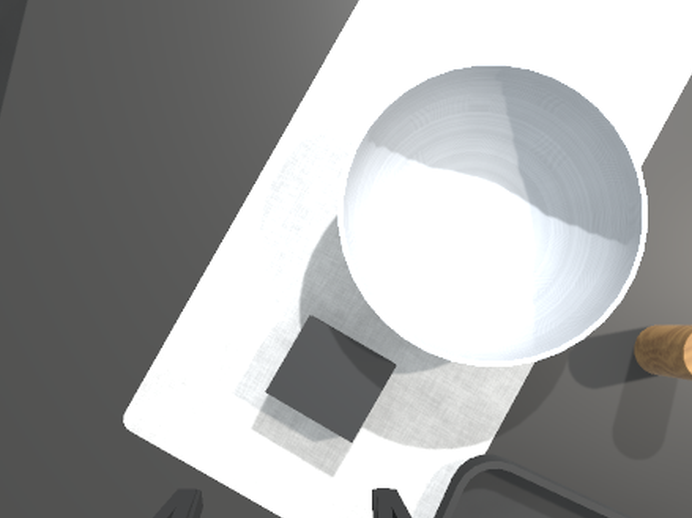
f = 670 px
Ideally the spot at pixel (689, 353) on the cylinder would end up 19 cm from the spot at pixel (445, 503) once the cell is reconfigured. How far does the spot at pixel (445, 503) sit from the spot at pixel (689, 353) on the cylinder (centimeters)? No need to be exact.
18 cm

